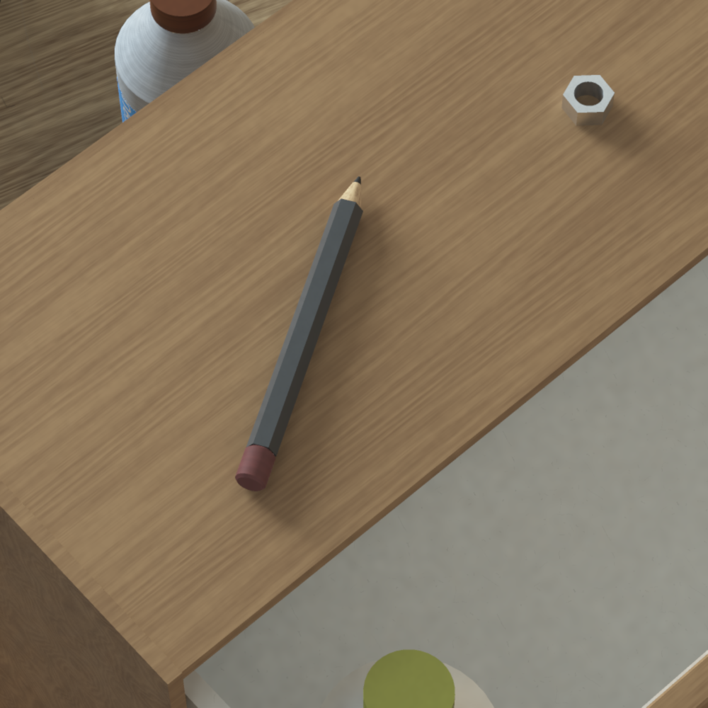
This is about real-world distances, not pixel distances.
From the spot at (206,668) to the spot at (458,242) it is 208 millimeters.
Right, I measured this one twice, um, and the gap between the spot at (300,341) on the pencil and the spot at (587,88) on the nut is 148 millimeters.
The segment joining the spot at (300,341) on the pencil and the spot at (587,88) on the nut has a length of 148 millimeters.
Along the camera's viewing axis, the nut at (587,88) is 1036 millimeters out.
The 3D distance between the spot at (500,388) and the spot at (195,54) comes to 374 millimeters.
